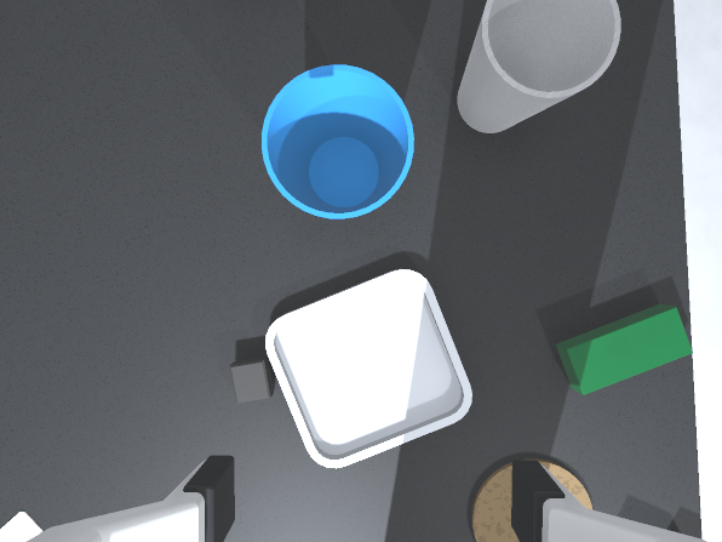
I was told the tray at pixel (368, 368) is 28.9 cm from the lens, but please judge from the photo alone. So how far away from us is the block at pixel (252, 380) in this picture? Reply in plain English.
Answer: The block at pixel (252, 380) sits 32.8 cm from the camera.
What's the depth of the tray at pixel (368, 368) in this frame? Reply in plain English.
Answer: The distance from the camera to the tray at pixel (368, 368) is 34.1 cm.
